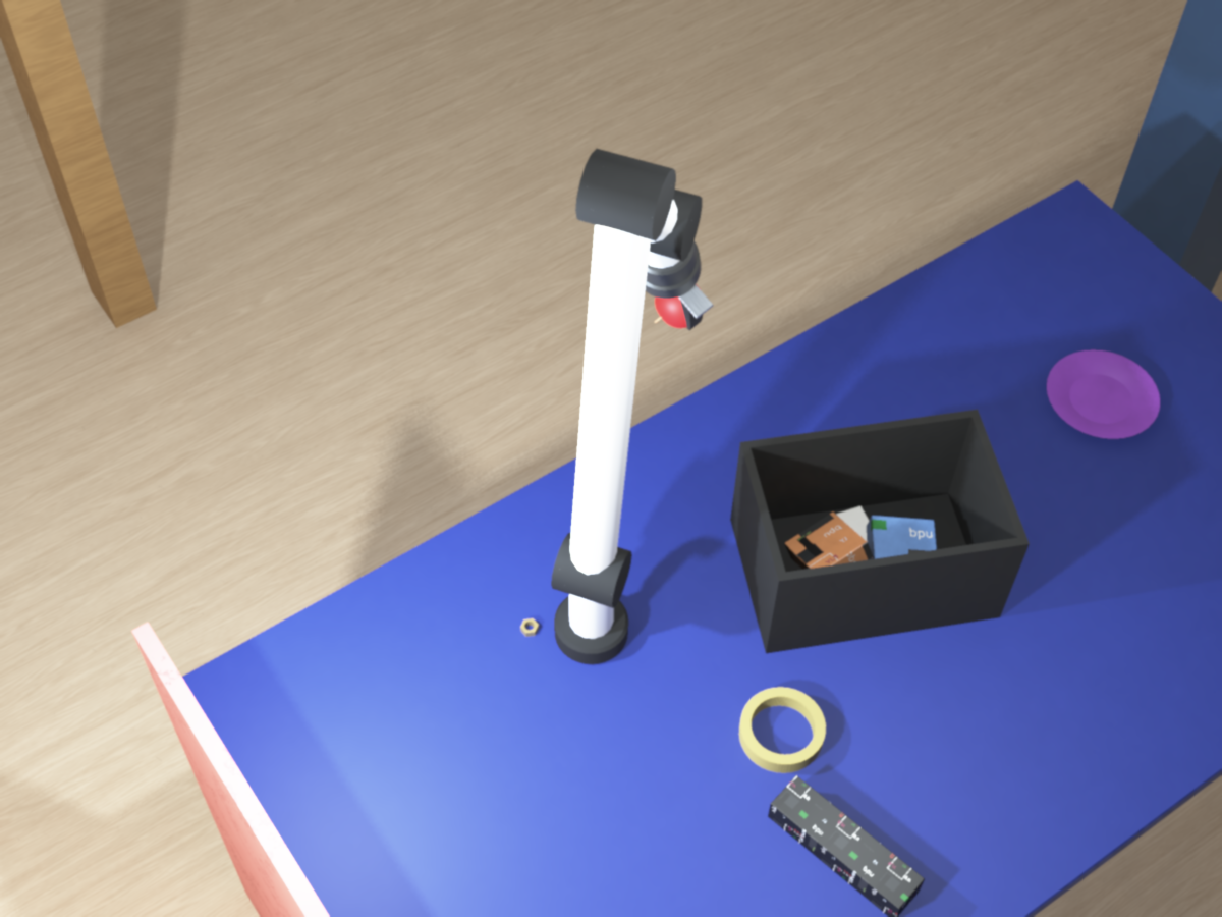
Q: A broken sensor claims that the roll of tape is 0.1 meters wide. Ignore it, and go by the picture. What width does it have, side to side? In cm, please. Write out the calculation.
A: Distance from the camera ~ 197.7 cm
Endpoints: (739, 730), (825, 730)
Apparent size = 825 - 739 = 86 px
Focal length ~ 1680 px
True size = distance from the camera * apparent size / focal length = 197.7 * 86 / 1680 = 10.1 cm
